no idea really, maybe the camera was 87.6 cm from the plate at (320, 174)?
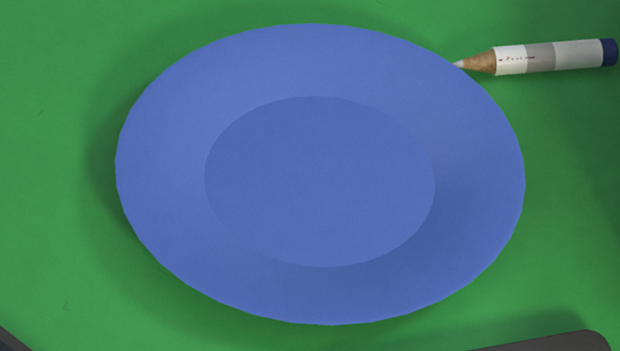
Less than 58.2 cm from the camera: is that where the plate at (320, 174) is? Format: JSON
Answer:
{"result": false}
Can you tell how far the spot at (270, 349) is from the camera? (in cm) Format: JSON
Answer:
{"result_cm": 70.4}
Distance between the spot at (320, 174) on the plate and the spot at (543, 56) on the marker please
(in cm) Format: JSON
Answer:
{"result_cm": 15.6}
